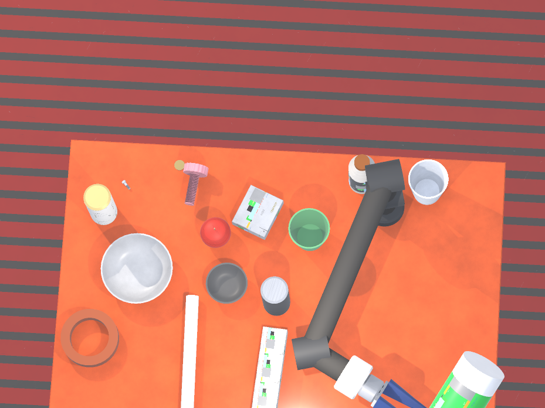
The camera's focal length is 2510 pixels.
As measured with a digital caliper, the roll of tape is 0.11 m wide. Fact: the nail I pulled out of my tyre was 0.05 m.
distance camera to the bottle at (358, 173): 4.8 m
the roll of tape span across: 0.11 m
